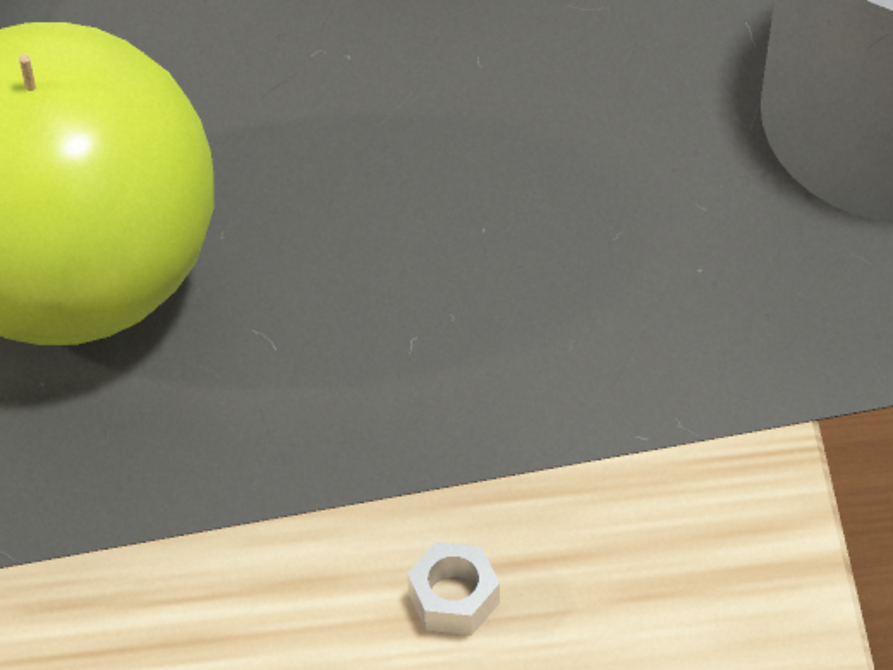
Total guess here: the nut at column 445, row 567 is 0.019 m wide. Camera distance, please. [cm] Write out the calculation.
Physical size ≈ 2.1 cm
Opposite edges: (410, 584), (499, 593)
Size in the image = sqrt((499 - 410)^2 + (593 - 584)^2) = 89 px
Focal length ≈ 2690 px
Distance from the camera = focal length * physical size / size in the image = 2690 * 2.1 / 89 = 63.5 cm
